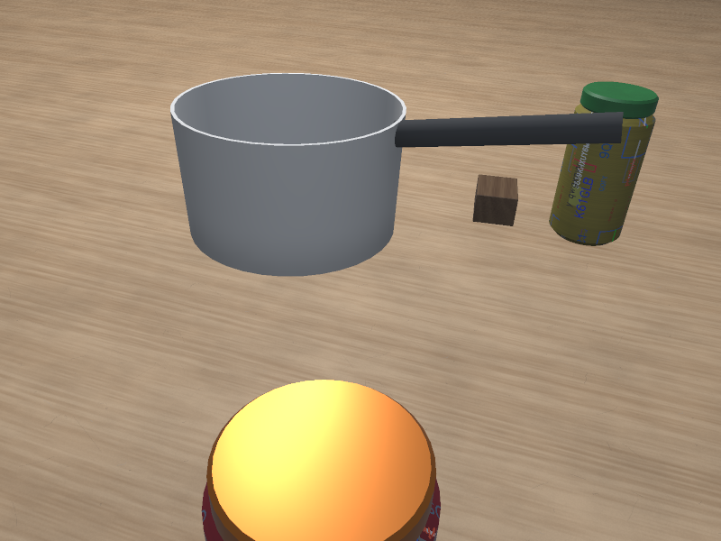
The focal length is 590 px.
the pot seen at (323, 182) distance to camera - 17.8 in
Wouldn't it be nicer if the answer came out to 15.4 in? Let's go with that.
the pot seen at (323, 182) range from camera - 17.8 in
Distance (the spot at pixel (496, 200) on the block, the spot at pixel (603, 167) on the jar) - 4 in
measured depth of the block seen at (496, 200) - 22.5 in
